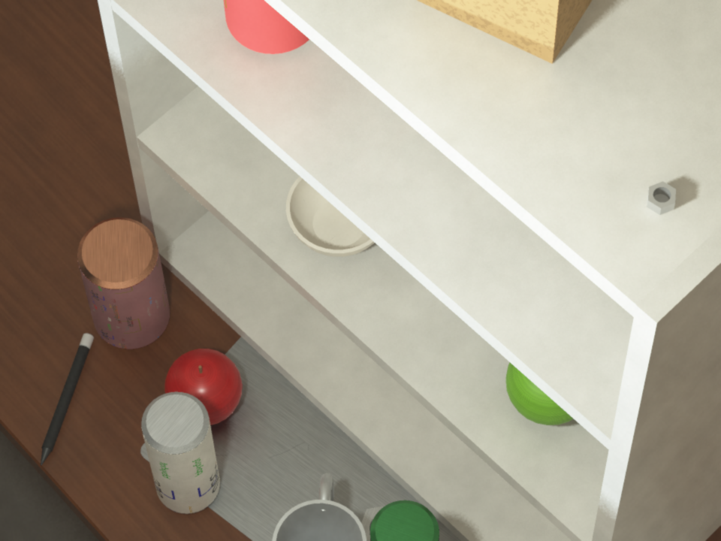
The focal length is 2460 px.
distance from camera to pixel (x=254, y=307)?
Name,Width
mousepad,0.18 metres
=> About 2.1 metres
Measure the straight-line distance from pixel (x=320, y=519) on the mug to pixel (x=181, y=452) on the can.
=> About 0.13 metres
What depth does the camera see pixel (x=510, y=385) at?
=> About 1.8 metres
